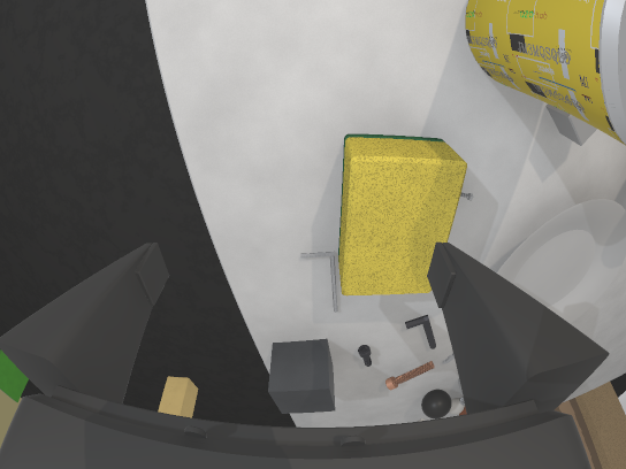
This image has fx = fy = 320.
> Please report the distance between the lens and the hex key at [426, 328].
Around 28.1 cm.
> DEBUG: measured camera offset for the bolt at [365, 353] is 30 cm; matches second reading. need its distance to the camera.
30 cm.
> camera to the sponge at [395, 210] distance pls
Around 16.9 cm.
